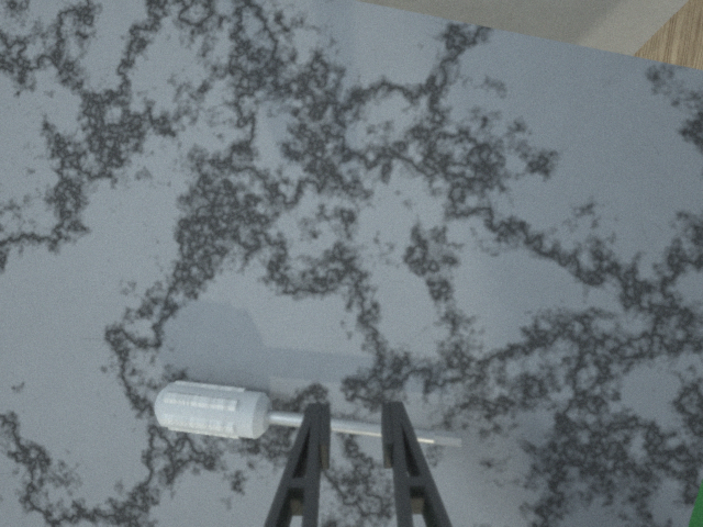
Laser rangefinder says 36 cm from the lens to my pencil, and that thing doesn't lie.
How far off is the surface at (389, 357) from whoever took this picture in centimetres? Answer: 18 centimeters
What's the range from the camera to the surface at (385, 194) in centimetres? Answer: 18.1 centimeters
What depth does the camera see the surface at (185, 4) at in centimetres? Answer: 19.4 centimeters
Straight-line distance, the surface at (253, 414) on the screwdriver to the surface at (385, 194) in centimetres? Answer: 9.8 centimeters
